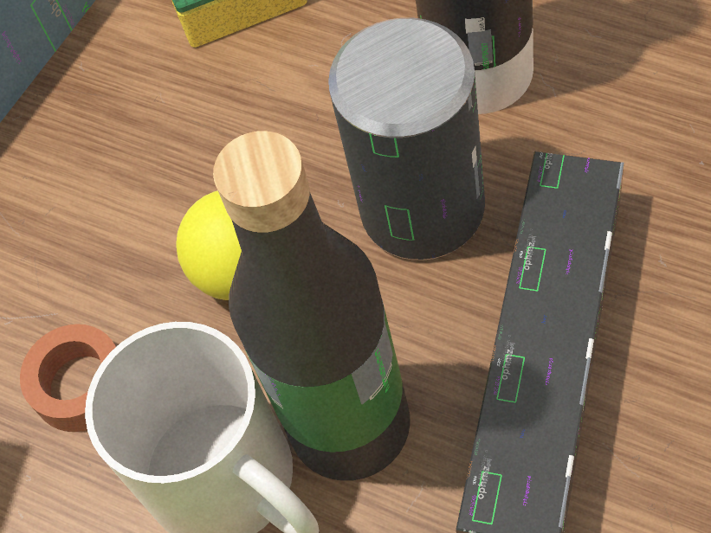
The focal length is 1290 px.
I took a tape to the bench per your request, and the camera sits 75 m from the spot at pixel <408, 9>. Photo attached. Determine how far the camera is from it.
About 75 centimetres, going by the photo. Is 75 m a typo?
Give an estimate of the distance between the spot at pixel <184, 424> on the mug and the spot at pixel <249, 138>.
Approx. 24.1 centimetres
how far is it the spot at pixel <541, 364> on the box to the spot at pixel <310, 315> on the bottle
Approx. 15.3 centimetres
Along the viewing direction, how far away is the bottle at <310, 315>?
Approx. 48.3 centimetres
